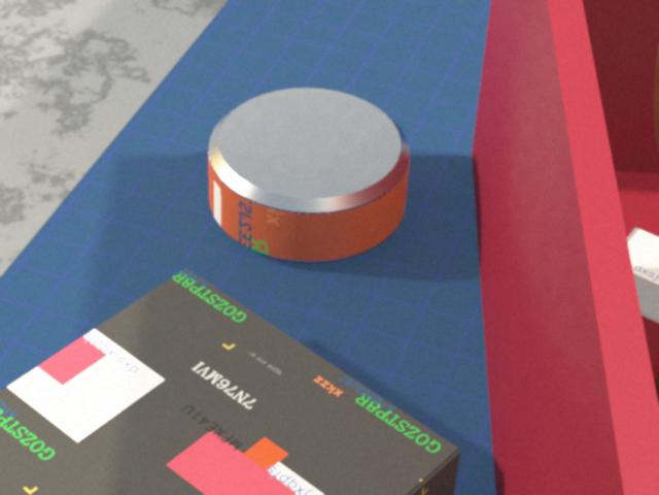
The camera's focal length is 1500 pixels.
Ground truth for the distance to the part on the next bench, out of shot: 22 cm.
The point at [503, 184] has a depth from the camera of 56 cm.
